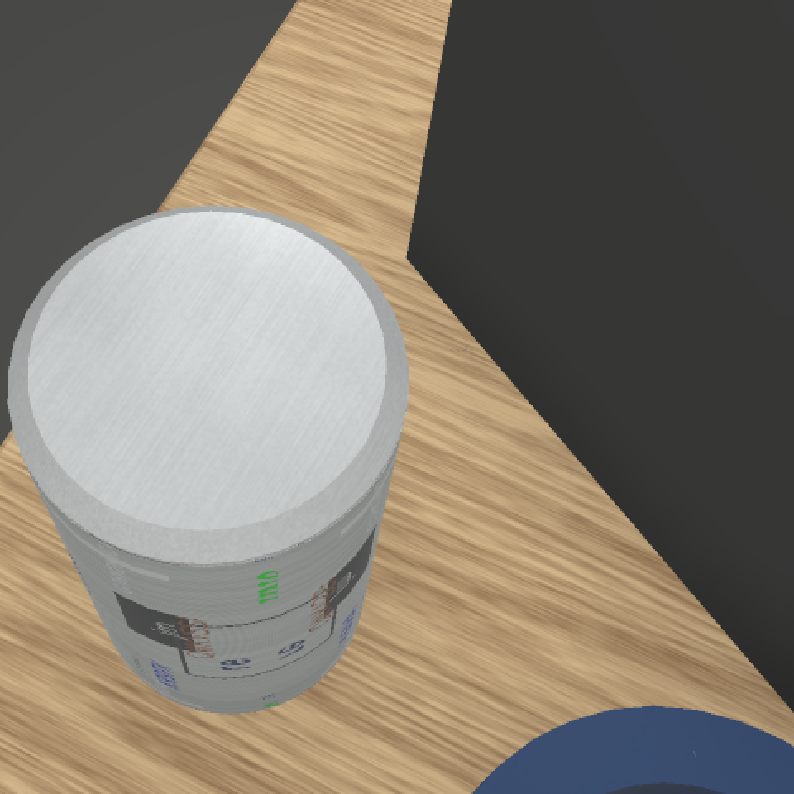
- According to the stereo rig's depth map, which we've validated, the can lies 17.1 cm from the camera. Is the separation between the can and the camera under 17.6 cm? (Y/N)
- Y
